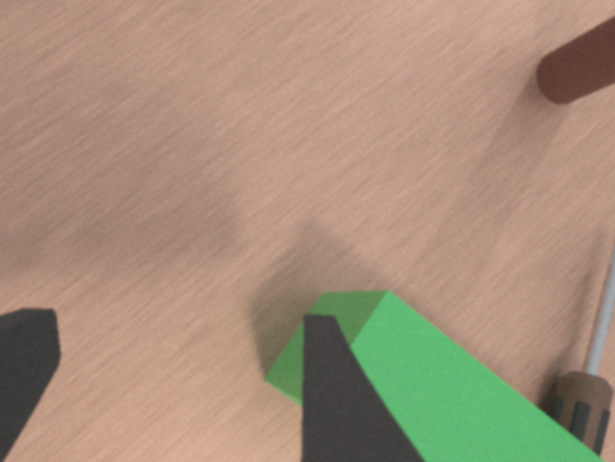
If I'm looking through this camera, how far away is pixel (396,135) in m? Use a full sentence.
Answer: Pixel (396,135) is at a depth of 0.212 m.
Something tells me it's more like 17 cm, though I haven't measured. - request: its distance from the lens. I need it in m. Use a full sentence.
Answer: The range from the camera to pixel (396,135) is 0.212 m.
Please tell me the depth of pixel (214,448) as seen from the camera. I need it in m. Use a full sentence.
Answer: In camera coordinates, pixel (214,448) has a depth of 0.184 m.
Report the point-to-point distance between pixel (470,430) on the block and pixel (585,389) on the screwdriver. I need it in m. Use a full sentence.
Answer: A string stretched from pixel (470,430) on the block to pixel (585,389) on the screwdriver would measure 0.072 m.
